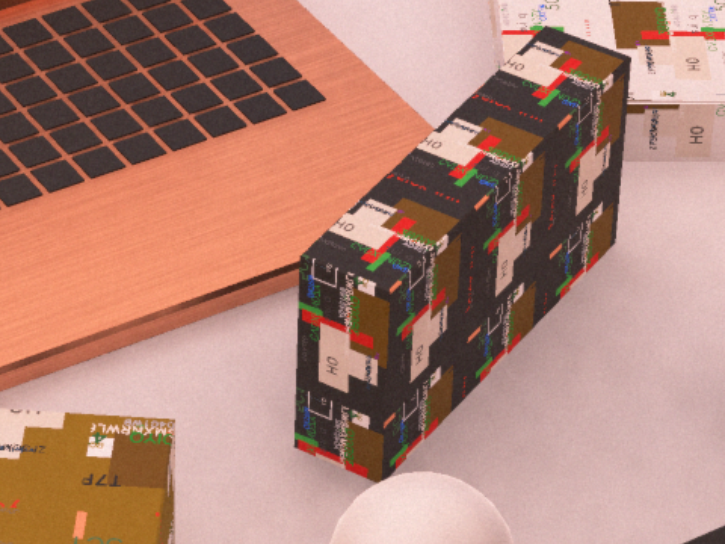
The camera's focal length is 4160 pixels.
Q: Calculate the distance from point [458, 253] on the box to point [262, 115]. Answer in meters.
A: 0.2 m.
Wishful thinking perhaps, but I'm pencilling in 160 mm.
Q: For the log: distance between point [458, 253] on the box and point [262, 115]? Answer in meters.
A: 0.2 m.
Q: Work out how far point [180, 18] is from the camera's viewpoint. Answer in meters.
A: 1.76 m.
